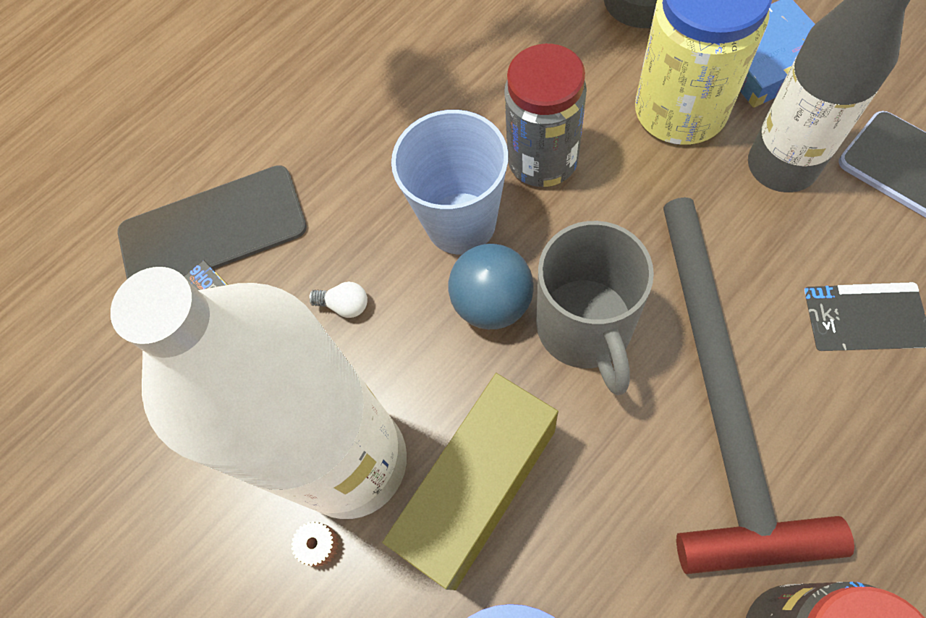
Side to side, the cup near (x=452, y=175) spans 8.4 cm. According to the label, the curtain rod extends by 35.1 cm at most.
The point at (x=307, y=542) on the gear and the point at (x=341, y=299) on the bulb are 18.4 cm apart.
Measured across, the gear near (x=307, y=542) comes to 3.1 cm.
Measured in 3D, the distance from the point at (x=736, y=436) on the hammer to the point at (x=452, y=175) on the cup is 30.1 cm.
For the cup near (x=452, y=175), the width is 8.4 cm.
